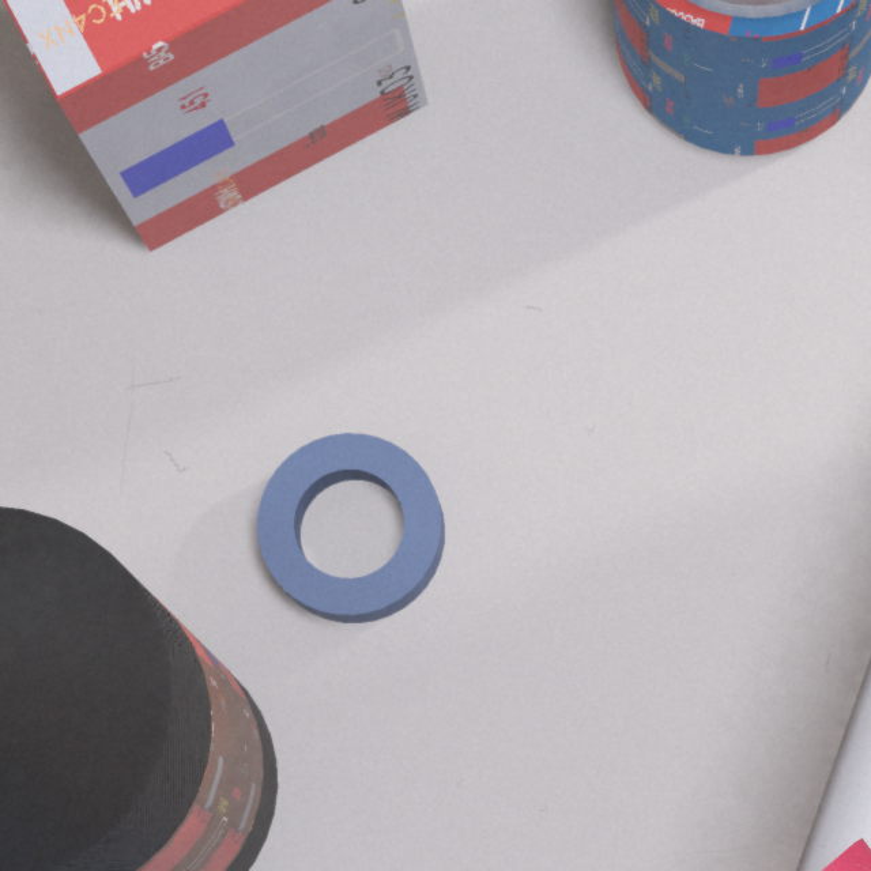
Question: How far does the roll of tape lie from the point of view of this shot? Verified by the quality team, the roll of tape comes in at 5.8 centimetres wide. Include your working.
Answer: Real size = 5.8 cm, as given
Endpoints: (263, 557), (437, 499)
Size in pixels = sqrt((437 - 263)^2 + (557 - 499)^2) = 183 px
Focal length: about 3790 px
Depth = focal length * real size / size in pixels = 3790 * 5.8 / 183 = 120.1 cm
